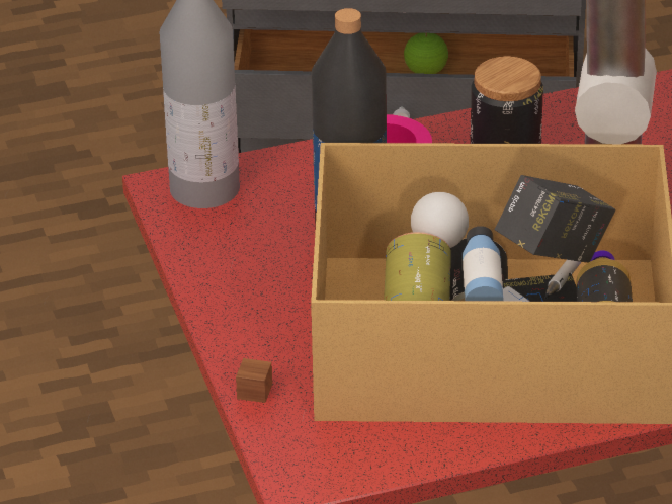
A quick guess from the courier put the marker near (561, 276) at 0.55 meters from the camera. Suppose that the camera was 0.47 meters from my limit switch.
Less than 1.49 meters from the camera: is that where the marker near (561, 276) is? No.
